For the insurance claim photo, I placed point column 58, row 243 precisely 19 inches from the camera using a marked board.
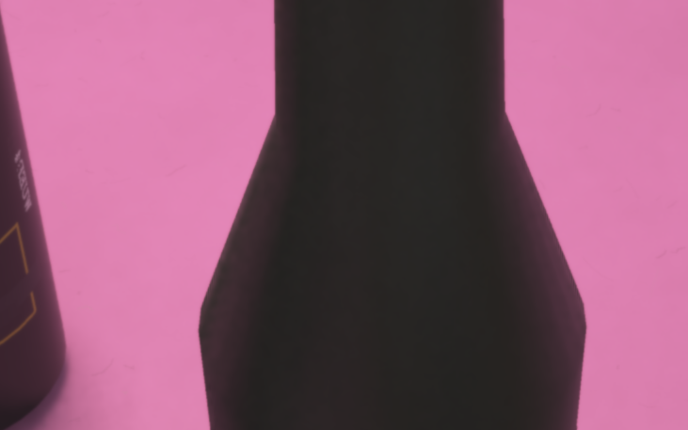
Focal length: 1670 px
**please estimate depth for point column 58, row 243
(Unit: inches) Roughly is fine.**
19 inches

